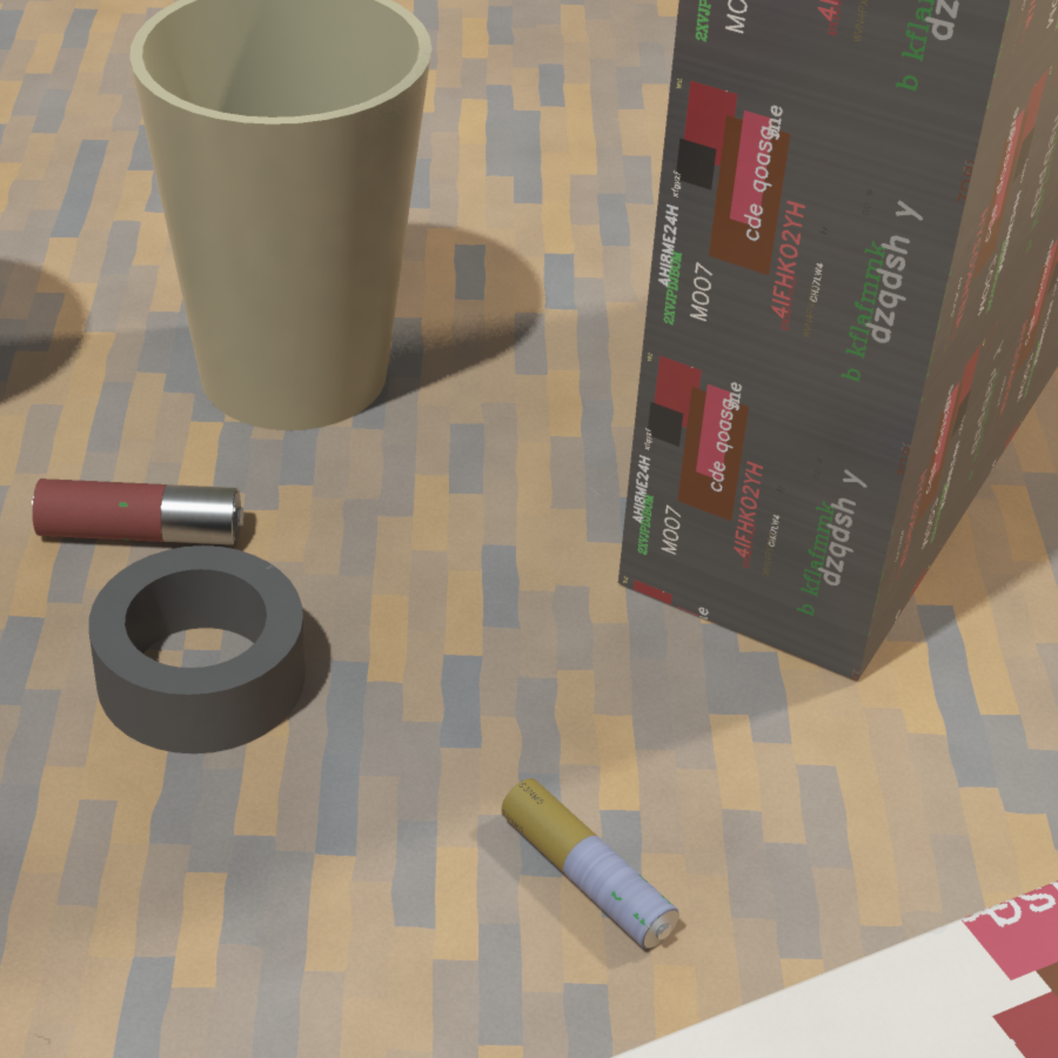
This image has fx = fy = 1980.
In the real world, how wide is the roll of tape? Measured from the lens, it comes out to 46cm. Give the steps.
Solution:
Depth ≈ 46.0 cm (as stated)
Endpoints: (92, 654), (303, 645)
Size in pixels = √((303 - 92)² + (654 - 645)²) = 211 px
Physical size = depth · size in pixels / focal length = 46.0 · 211 / 1980 = 4.9 cm
